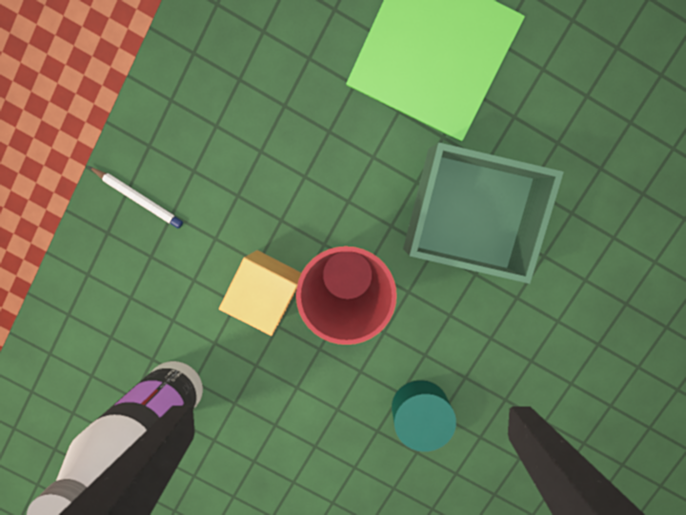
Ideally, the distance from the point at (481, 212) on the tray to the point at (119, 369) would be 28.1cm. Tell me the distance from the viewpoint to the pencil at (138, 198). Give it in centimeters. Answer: 35.8cm
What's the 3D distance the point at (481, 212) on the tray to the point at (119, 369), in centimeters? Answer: 35.5cm
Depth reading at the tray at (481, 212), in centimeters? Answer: 35.8cm
